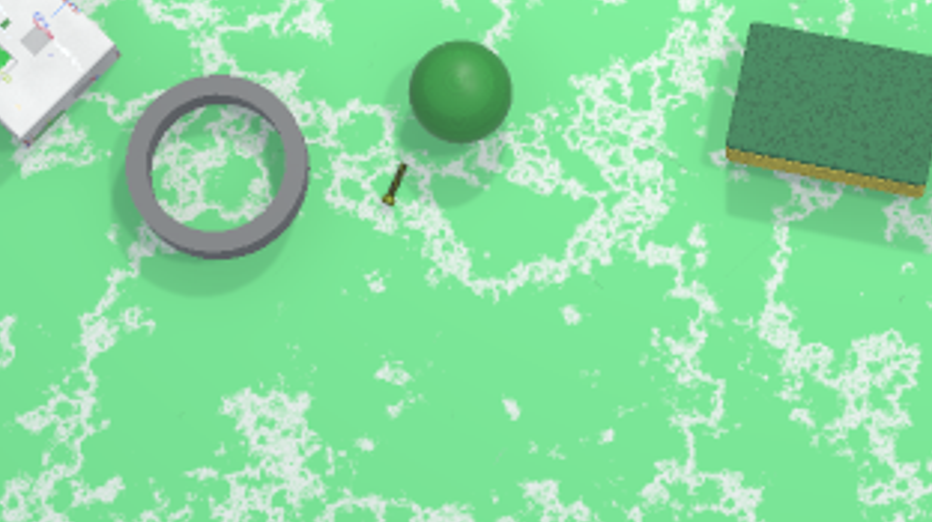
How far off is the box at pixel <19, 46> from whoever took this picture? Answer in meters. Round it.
~2.3 meters
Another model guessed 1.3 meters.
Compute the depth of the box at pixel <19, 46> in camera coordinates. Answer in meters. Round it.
~2.3 meters
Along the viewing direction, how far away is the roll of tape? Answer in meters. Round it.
~2.3 meters
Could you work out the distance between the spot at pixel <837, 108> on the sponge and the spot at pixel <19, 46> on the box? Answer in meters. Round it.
~0.4 meters
